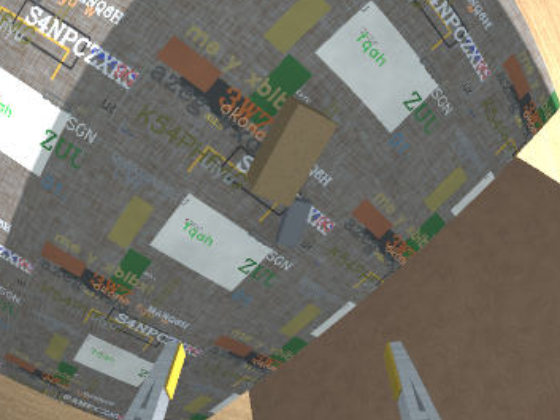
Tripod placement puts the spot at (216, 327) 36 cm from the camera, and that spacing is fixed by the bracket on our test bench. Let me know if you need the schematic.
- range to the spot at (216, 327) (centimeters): 36
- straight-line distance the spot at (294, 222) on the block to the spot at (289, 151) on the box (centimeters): 8
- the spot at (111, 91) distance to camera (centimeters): 23.1
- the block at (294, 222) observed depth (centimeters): 29.9
